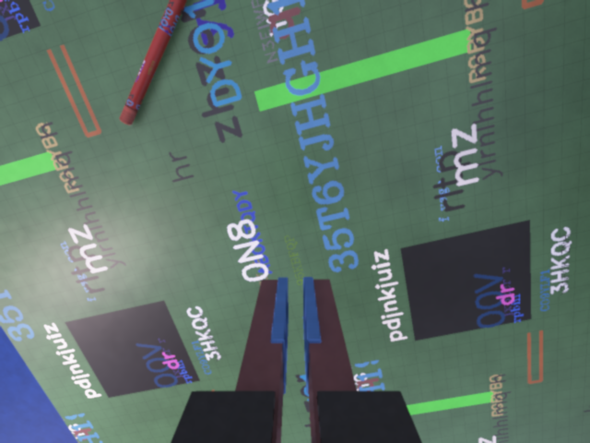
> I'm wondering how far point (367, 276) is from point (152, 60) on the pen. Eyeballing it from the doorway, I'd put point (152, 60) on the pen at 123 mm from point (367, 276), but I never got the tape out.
They're about 228 mm apart.
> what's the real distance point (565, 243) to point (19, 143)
Roughly 440 mm.
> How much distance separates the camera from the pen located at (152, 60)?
Roughly 178 mm from the viewpoint.
